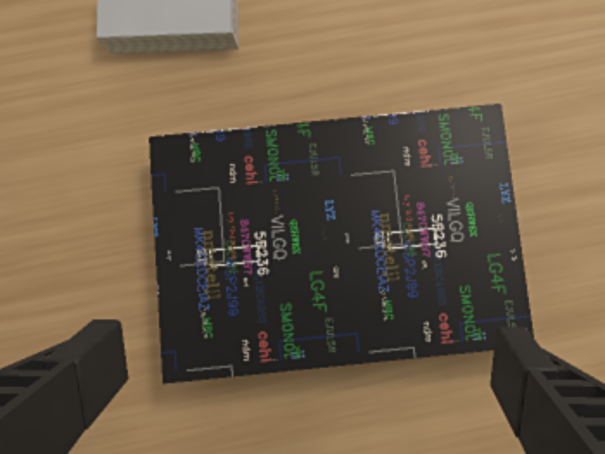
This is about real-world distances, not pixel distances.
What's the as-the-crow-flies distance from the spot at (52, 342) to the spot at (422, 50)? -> 0.252m.
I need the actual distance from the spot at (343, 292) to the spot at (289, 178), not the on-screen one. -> 0.061m.
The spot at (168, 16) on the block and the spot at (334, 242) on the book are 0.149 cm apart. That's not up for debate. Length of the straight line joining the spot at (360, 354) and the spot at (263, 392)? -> 0.06m.
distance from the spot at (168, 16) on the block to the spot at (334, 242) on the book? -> About 0.149m, going by the photo. Is 0.149 cm a typo?
